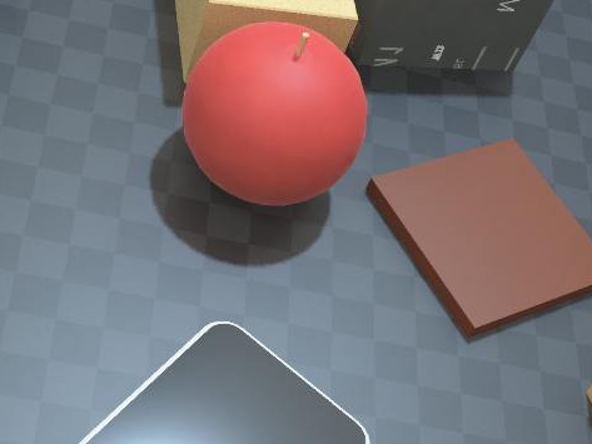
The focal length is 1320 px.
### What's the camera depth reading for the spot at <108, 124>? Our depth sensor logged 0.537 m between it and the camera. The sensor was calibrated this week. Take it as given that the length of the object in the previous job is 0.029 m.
0.537 m

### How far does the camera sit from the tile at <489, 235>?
0.548 m

